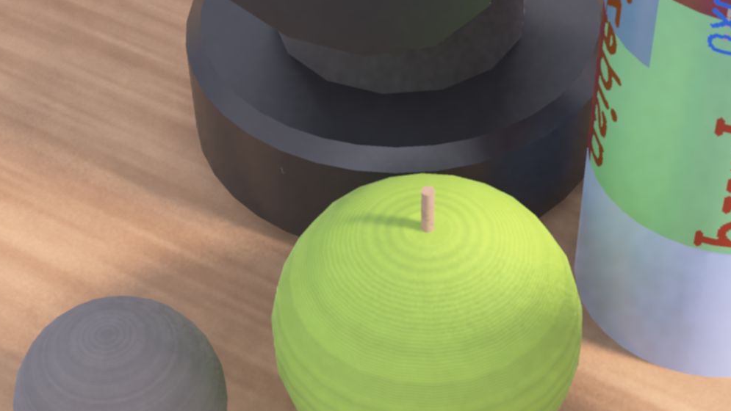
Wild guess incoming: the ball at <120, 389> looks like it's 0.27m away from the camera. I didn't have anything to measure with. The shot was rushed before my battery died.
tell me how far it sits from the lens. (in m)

0.298

